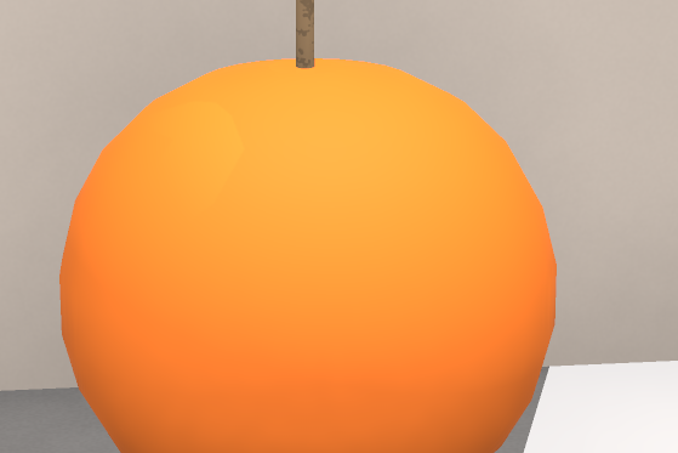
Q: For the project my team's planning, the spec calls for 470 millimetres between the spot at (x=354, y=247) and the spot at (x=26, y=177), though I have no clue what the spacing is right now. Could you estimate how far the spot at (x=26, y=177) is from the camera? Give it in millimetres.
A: 362 millimetres.
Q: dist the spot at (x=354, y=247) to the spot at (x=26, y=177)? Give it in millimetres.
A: 93 millimetres.
